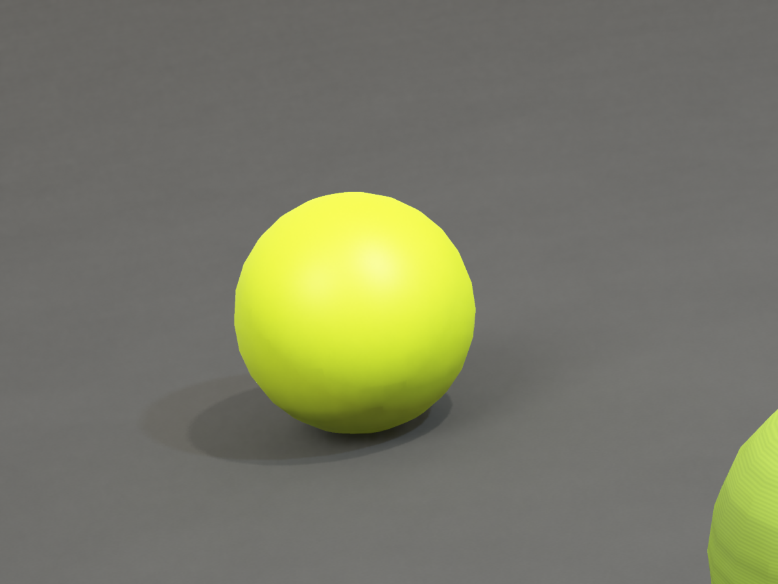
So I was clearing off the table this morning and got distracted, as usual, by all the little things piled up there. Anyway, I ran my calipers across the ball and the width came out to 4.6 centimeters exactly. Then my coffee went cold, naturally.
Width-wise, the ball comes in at 4.6 centimeters.
